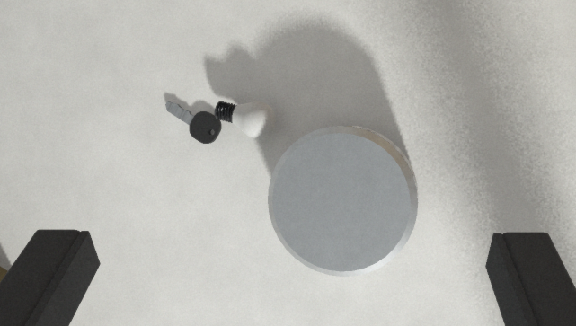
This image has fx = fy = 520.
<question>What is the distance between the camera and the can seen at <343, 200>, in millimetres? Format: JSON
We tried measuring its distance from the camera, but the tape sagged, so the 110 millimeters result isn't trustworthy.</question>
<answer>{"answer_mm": 283}</answer>
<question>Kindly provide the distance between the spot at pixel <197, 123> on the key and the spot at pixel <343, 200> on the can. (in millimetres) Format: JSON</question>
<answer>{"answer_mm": 113}</answer>
